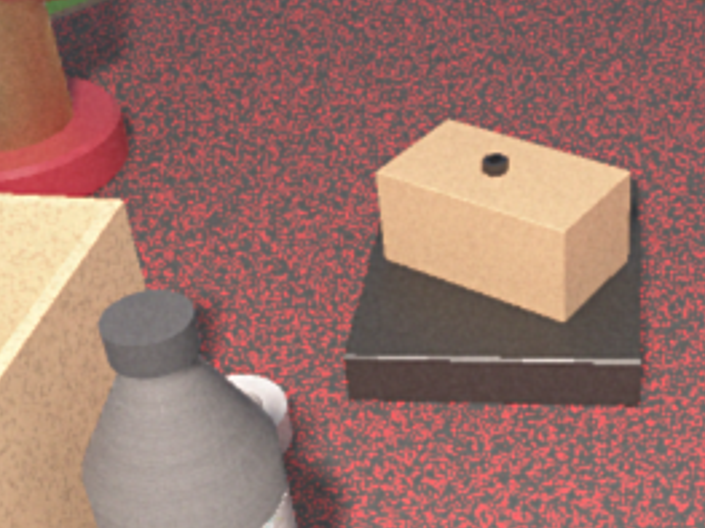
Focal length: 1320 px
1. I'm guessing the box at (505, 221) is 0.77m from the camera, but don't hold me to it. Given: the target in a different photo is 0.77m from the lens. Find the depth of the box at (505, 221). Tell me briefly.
The box at (505, 221) sits 0.65m from the camera.
